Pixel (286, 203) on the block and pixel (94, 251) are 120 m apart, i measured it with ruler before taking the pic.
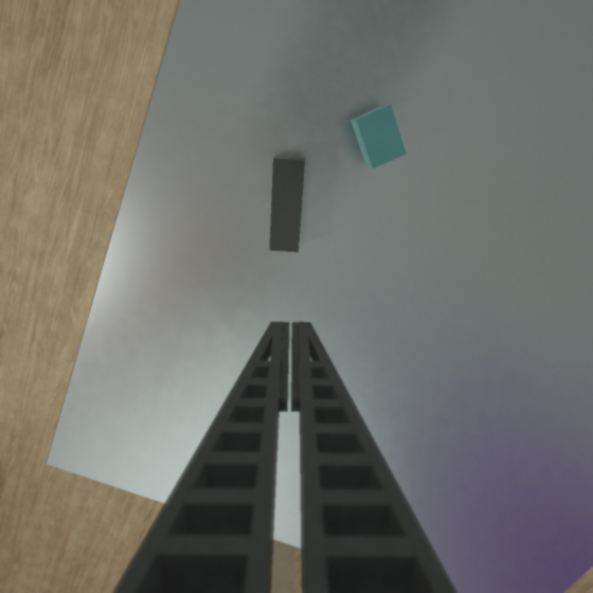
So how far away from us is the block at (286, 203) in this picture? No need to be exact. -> 42 centimeters
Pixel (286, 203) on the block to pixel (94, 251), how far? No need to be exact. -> 120 m can't be right. It looks like about 122 centimeters.
